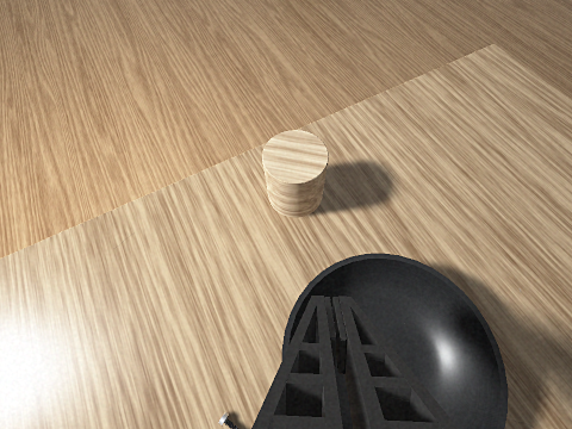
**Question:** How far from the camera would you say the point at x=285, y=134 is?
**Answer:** That's 18.2 centimetres.

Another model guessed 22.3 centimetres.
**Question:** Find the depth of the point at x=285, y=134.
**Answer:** Depth: 18.2 centimetres.

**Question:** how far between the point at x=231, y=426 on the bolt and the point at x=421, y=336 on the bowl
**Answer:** About 11.2 centimetres apart.

